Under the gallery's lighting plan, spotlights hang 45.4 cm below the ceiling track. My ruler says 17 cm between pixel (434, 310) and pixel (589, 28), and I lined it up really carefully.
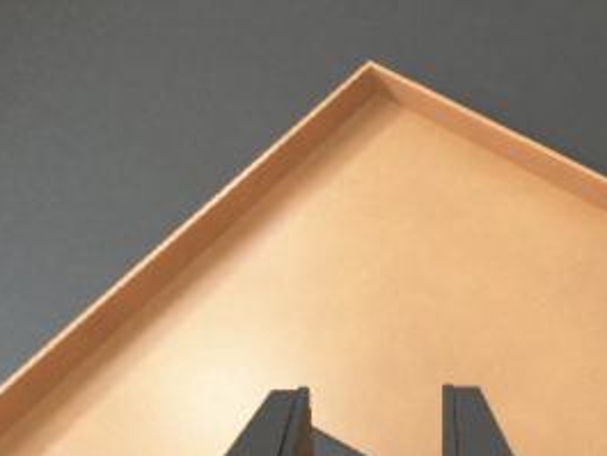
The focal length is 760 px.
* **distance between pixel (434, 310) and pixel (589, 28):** 17 cm.
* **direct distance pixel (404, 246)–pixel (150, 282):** 9.8 cm.
